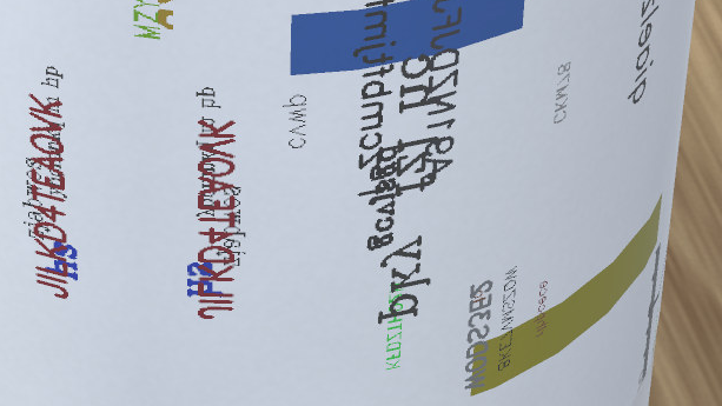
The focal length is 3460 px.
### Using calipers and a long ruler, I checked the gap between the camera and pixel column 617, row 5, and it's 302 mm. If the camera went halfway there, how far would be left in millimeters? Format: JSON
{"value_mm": 151}

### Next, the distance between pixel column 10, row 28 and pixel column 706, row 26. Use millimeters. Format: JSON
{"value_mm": 191}

